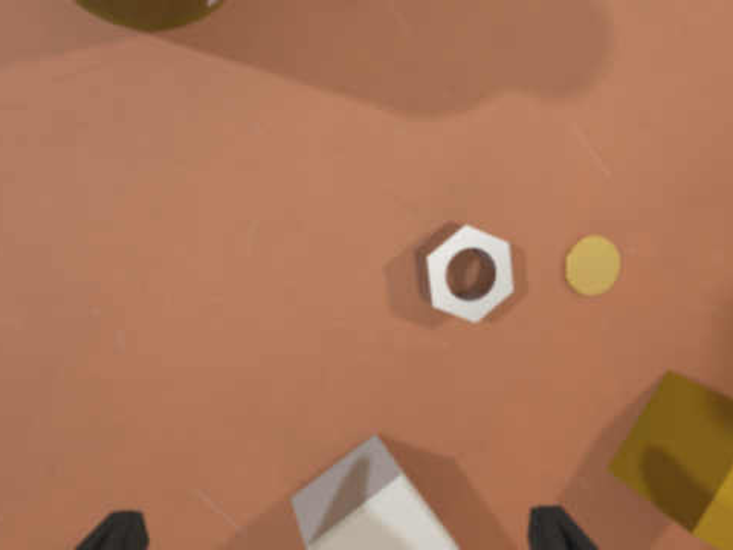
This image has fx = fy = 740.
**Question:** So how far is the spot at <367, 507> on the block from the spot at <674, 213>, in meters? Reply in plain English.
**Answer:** Roughly 0.141 m.

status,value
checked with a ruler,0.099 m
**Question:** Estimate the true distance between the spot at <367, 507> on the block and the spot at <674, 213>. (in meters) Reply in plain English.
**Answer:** You said it's 0.099 m.

